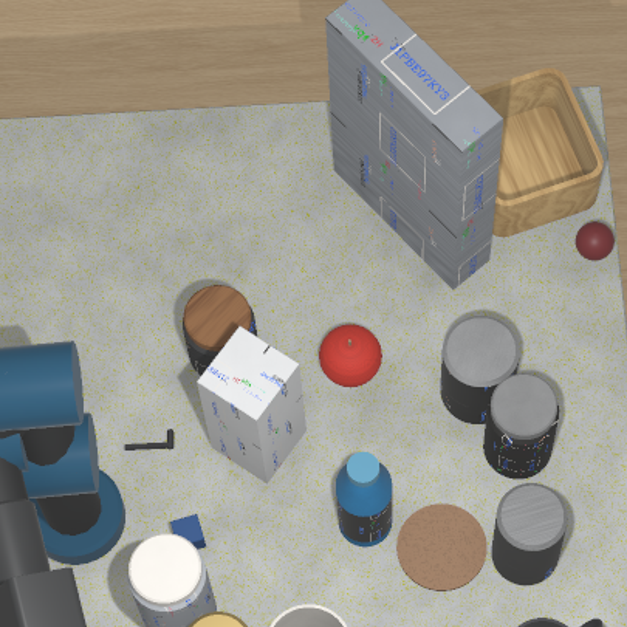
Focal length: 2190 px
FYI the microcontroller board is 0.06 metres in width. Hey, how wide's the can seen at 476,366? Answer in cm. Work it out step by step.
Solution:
Depth: about 208.4 cm
Edge pixels: (441, 368), (515, 371)
Span in pixels = sqrt((515 - 441)^2 + (371 - 368)^2) = 74 px
Physical span = depth * span in pixels / focal length = 208.4 * 74 / 2190 = 7.0 cm
